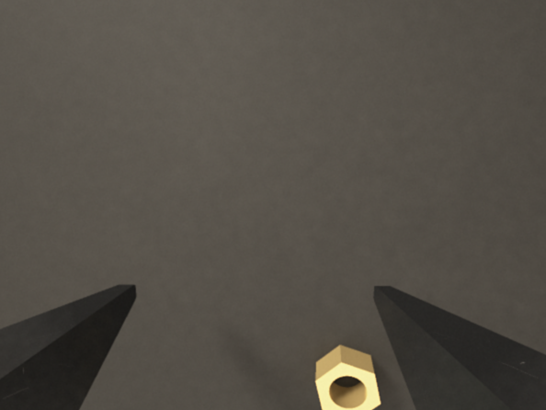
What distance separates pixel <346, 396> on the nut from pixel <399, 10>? Close to 124 millimeters.
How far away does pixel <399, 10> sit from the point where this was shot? Approximately 102 millimeters.
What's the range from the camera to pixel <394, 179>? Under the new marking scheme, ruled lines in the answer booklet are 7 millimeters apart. The camera is 112 millimeters from pixel <394, 179>.
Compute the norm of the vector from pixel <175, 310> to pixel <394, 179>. Roughly 89 millimeters in a straight line.
